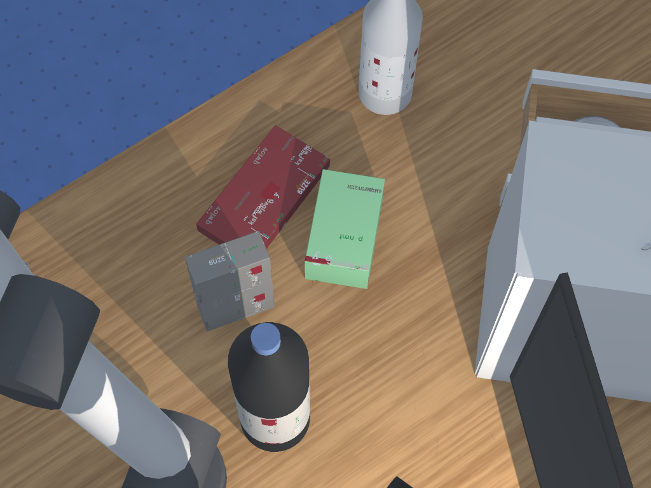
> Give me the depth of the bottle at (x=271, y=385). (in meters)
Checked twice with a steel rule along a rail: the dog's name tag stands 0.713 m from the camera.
1.285 m
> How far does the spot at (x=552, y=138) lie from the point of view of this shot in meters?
1.297 m
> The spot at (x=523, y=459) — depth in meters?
1.51 m
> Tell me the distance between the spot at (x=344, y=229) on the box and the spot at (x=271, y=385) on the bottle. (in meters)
0.336 m
